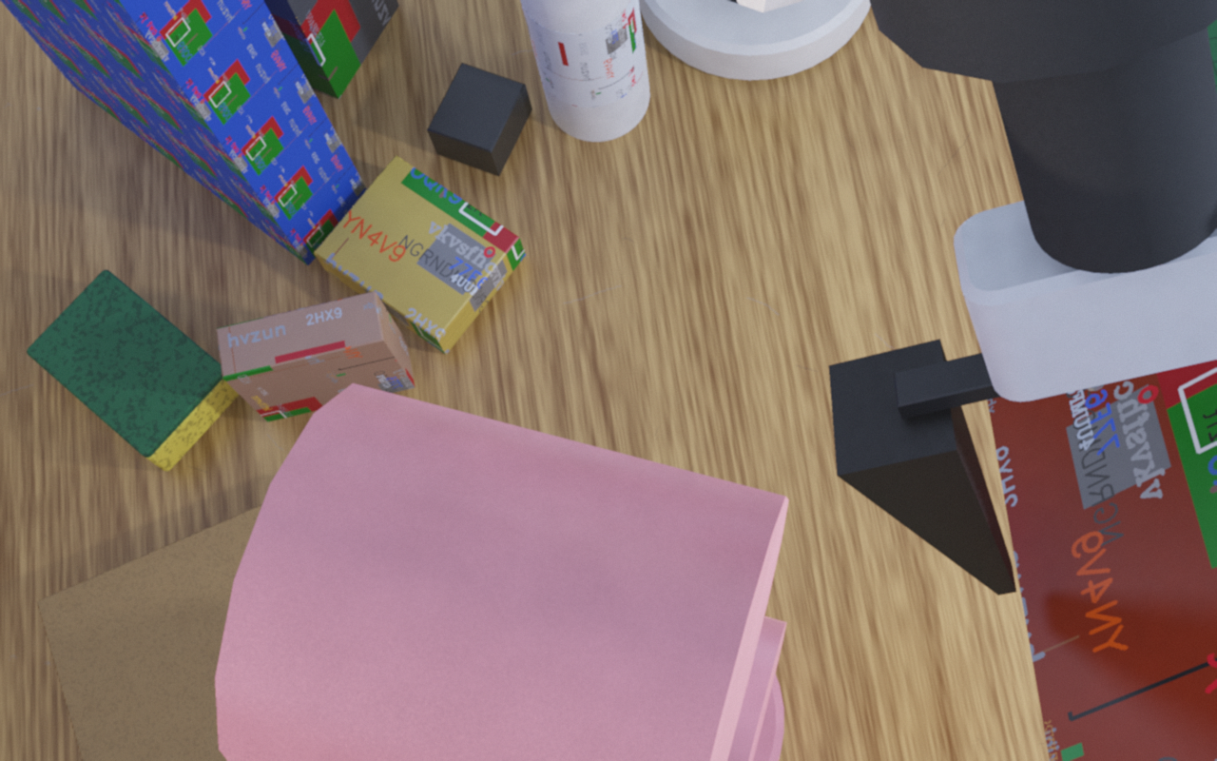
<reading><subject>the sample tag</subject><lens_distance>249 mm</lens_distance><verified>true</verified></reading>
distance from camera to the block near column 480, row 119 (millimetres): 837
